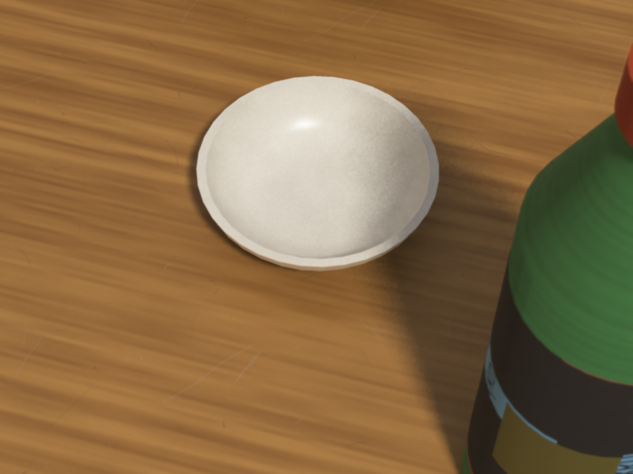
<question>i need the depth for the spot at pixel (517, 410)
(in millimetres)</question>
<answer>roughly 322 mm</answer>
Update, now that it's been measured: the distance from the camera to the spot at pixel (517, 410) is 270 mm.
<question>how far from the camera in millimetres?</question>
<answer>270 mm</answer>
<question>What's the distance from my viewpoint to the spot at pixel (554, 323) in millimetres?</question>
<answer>roughly 239 mm</answer>
